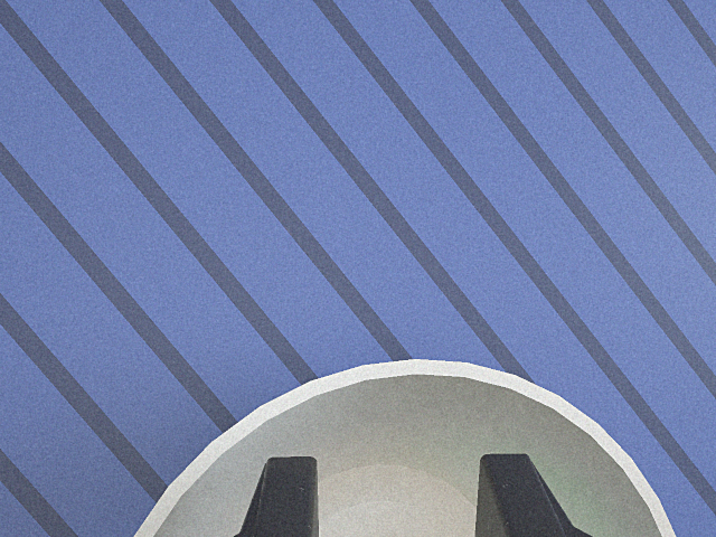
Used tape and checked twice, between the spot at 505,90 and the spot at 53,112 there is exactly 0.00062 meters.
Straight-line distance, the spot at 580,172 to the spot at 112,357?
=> around 0.136 meters
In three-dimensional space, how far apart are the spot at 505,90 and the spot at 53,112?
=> 0.00062 meters can't be right. It looks like about 0.12 meters.
